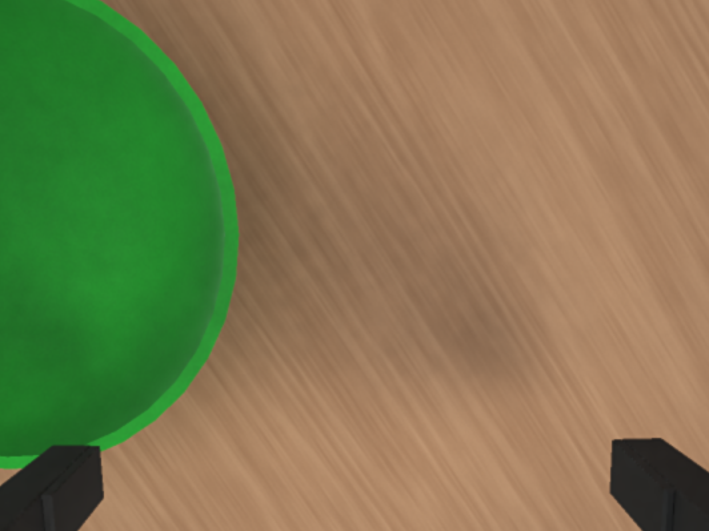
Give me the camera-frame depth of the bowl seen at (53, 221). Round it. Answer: 6 inches
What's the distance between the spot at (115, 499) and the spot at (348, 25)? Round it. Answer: 6 inches
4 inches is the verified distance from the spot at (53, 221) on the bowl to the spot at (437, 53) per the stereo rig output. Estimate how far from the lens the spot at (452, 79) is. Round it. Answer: 6 inches
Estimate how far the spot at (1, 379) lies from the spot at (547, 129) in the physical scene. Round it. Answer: 6 inches
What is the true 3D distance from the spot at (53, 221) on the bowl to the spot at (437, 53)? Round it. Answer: 4 inches
